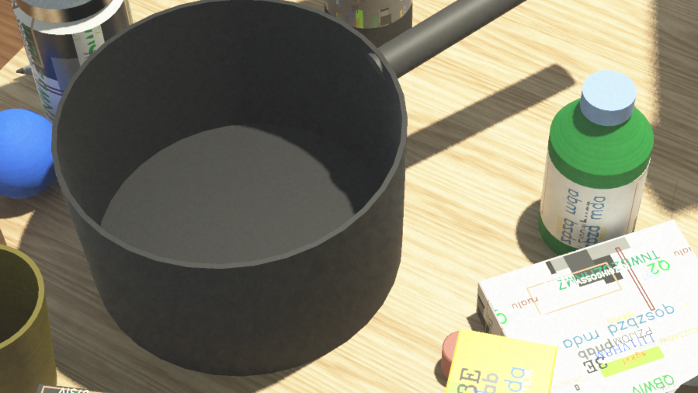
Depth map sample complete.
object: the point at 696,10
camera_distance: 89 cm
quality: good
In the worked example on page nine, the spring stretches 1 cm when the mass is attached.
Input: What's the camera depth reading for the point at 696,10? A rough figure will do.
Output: 89 cm
